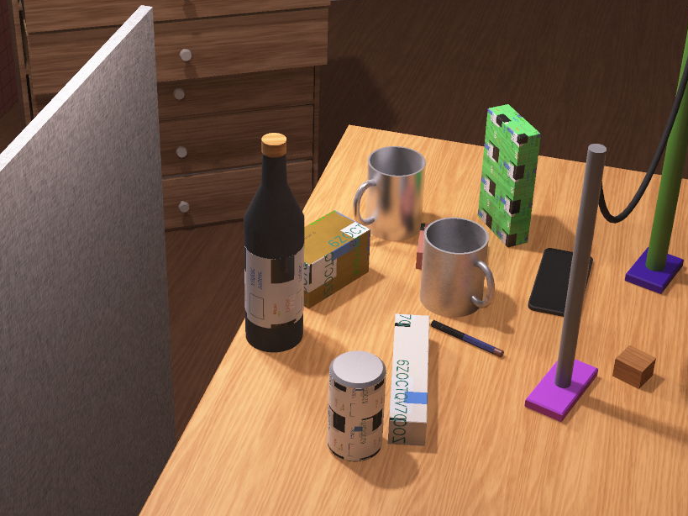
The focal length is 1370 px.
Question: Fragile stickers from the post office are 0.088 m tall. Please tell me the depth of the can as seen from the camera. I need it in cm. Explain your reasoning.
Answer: Physical size ≈ 13.3 cm
Opposite edges: (353, 461), (358, 351)
Size in the image = √((358 - 353)² + (461 - 351)²) = 110 px
Distance from the camera = focal length · physical size / size in the image = 1370 · 13.3 / 110 = 165.6 cm
